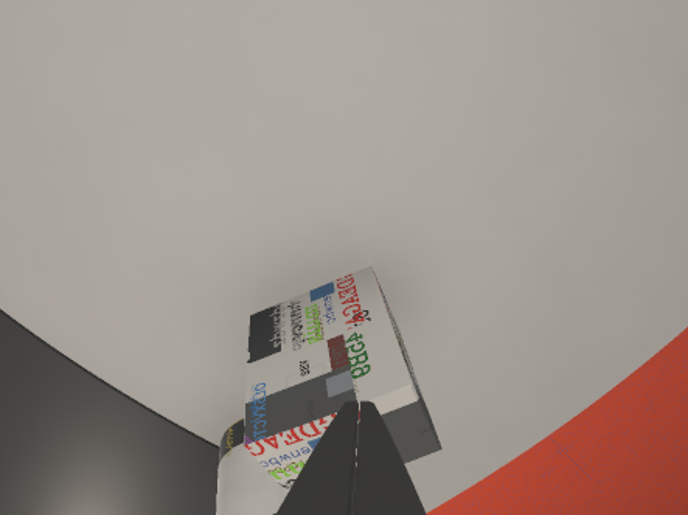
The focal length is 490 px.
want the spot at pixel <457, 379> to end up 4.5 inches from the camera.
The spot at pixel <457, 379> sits 10.6 inches from the camera.
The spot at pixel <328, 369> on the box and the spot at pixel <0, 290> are 6.9 inches apart.
